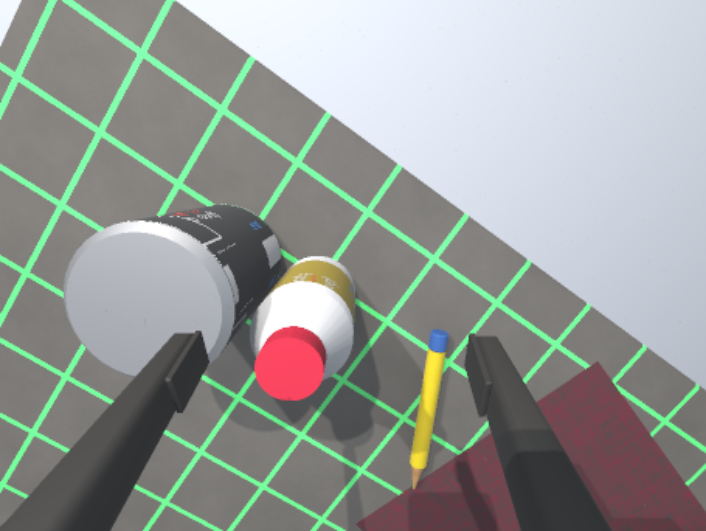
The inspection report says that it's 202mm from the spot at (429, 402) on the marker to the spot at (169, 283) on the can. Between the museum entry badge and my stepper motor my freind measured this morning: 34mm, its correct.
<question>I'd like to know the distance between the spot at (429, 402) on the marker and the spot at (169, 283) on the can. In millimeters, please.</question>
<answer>202mm</answer>
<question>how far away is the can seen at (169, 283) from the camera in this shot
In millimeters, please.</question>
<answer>166mm</answer>
